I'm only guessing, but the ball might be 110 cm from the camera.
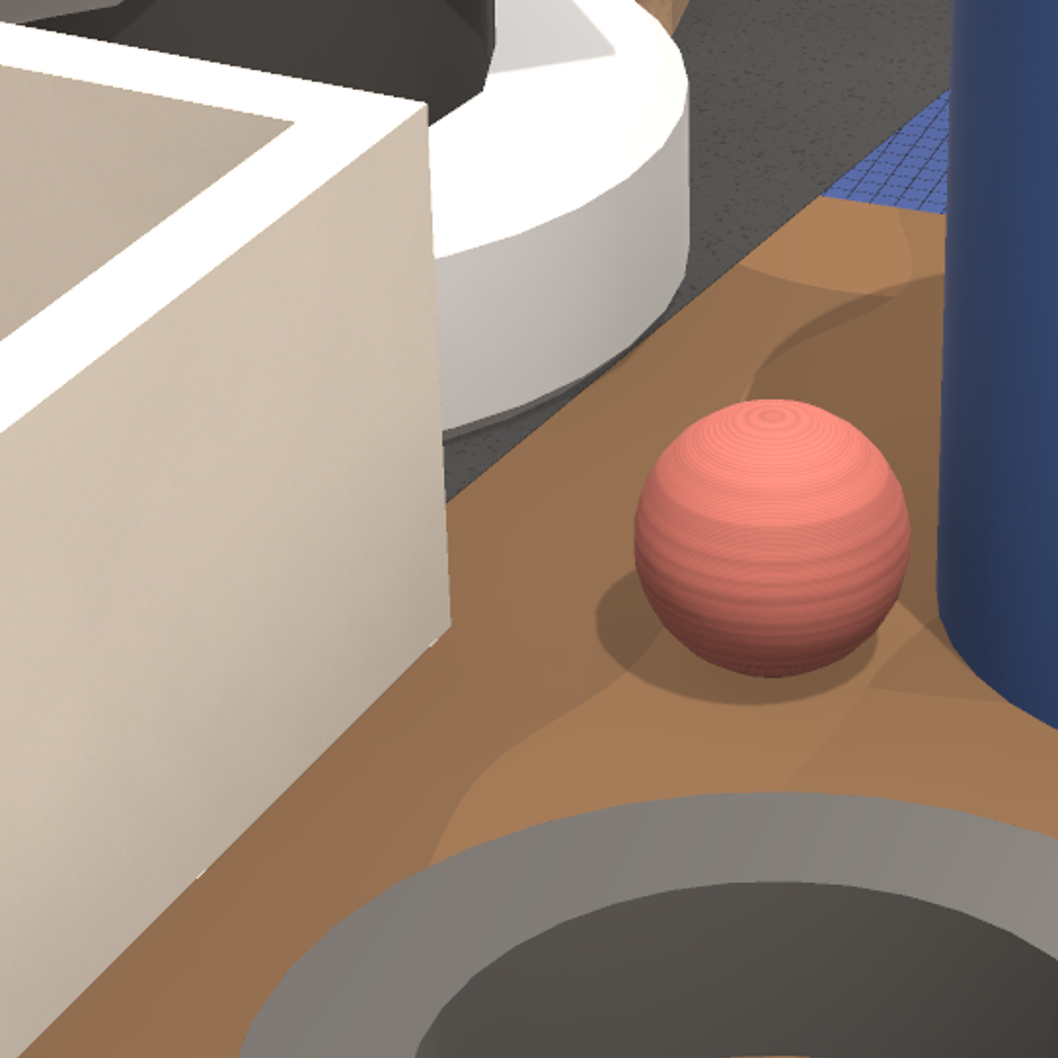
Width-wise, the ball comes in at 4 cm.
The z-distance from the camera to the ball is 51 cm.
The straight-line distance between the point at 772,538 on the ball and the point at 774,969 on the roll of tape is 7 cm.
